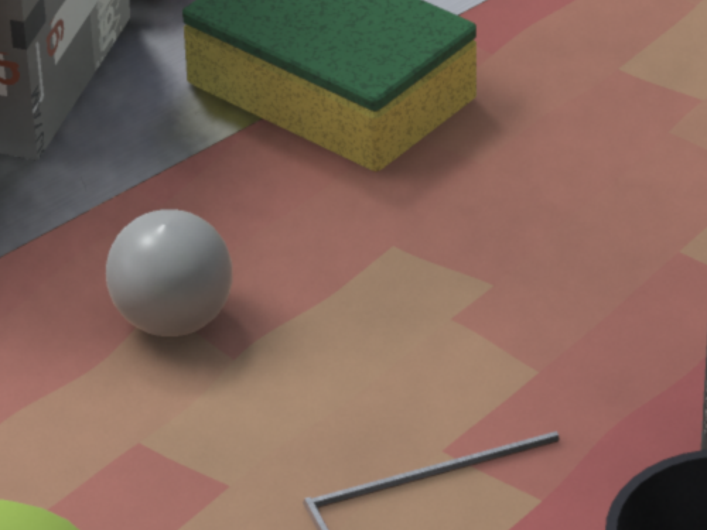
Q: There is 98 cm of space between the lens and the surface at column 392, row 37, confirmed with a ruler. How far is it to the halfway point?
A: It works out to 49 cm.
